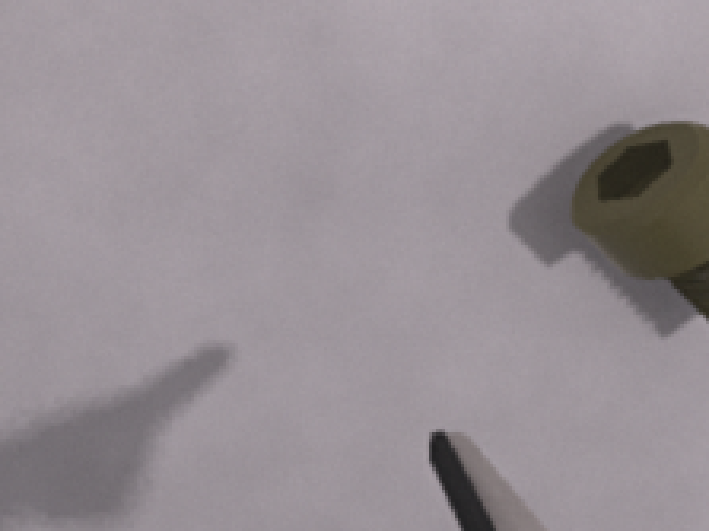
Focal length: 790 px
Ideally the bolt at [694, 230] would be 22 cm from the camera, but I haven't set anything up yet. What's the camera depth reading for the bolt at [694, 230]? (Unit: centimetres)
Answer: ~16.4 centimetres
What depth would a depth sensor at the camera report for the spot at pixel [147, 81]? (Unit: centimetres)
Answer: ~16 centimetres
